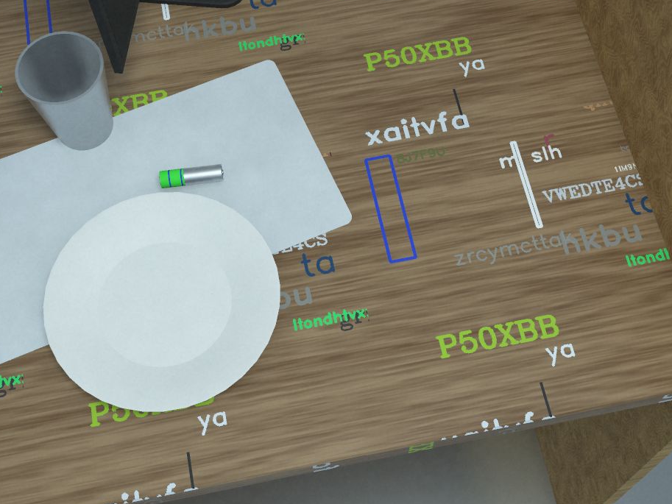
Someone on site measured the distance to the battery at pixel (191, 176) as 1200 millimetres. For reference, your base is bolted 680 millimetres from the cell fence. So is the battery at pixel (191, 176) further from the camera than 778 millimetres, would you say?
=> yes
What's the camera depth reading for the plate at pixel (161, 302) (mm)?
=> around 1150 millimetres
